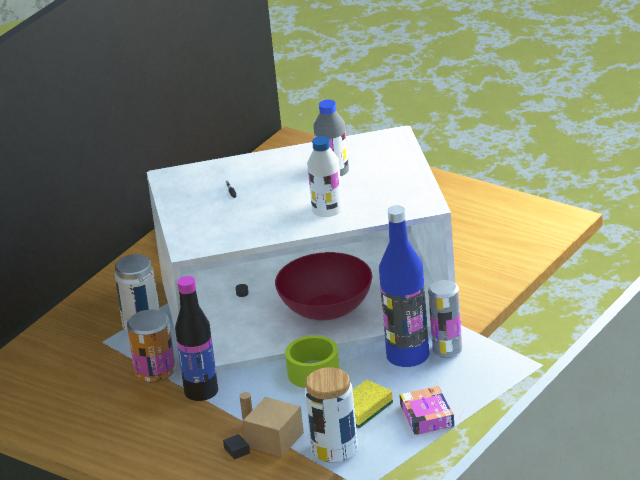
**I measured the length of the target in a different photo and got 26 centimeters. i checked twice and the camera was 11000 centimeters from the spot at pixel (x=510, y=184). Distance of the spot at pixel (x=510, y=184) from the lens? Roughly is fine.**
11000 centimeters can't be right. It looks like about 648 centimeters.

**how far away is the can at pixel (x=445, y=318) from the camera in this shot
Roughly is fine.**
About 424 centimeters.

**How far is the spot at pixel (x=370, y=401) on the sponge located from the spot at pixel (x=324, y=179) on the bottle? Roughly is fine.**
About 39 centimeters.

